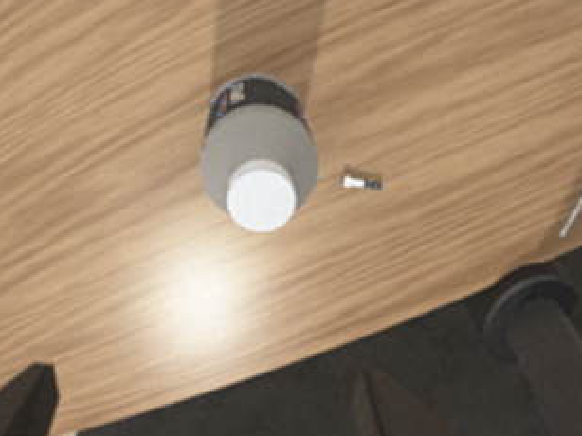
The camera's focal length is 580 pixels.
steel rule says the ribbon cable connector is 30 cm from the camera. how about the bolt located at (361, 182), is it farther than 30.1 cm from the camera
Yep

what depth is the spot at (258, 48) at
34.4 cm

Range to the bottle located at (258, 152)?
26.5 cm

